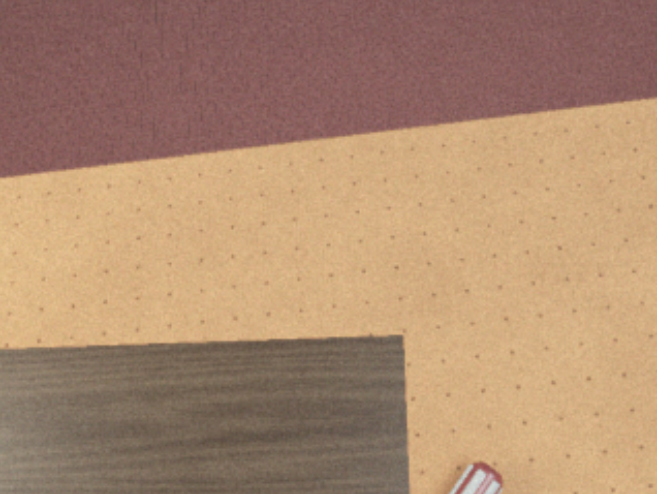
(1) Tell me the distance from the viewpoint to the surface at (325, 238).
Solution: 422 mm.
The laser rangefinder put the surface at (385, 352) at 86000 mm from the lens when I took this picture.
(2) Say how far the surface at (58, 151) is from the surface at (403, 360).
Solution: 1204 mm.
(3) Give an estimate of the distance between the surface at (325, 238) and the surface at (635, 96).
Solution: 1107 mm.
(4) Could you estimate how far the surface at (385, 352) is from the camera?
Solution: 86000 mm can't be right. It looks like about 390 mm.
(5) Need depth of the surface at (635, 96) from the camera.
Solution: 1294 mm.
